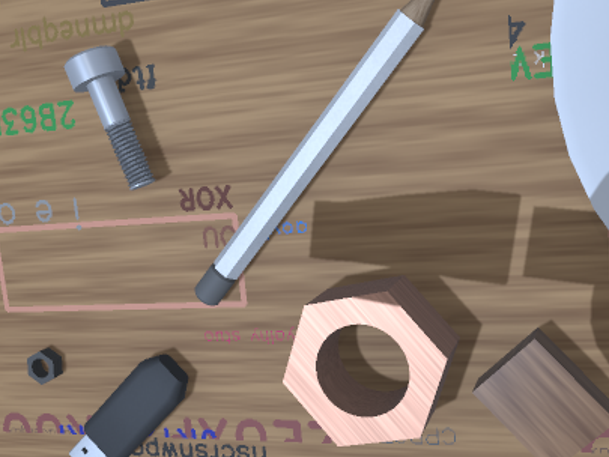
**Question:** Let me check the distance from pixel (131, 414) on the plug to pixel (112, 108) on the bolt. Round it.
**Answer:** 0.09 m

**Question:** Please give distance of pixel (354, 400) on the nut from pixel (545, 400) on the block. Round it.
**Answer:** 0.05 m

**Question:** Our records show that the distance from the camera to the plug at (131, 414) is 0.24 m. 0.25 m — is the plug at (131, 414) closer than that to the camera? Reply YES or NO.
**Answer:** YES

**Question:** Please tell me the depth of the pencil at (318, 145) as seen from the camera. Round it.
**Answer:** 0.21 m

